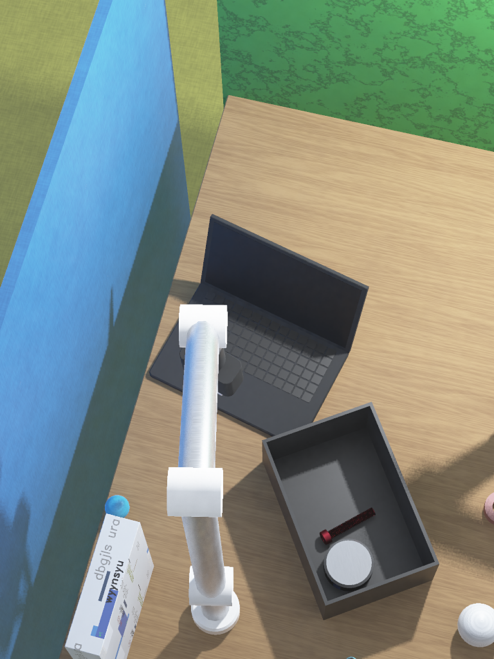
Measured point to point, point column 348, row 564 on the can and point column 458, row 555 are 20 cm apart.
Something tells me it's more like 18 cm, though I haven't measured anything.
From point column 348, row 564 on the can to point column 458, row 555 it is 20 cm.
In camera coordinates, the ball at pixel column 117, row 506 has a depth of 263 cm.
